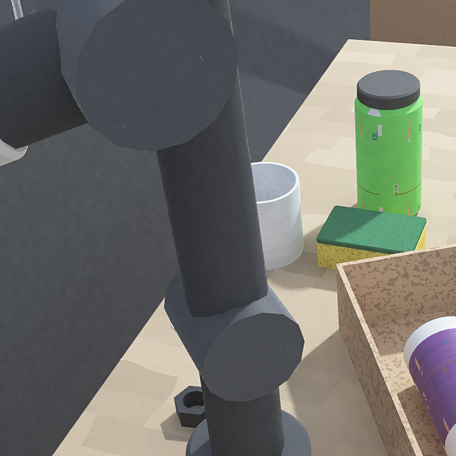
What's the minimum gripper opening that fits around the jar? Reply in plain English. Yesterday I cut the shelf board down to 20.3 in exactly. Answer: Approximately 2.6 in.
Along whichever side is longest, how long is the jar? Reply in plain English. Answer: I make the jar about 5.8 in.
